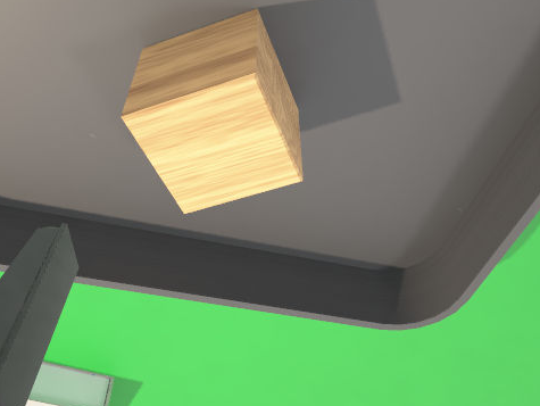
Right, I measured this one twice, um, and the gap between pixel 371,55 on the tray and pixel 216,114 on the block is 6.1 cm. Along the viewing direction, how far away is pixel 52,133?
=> The depth is 20.7 cm.
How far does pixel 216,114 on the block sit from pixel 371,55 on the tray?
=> Straight line: 6.1 cm.
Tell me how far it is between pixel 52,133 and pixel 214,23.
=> It comes to 7.3 cm.
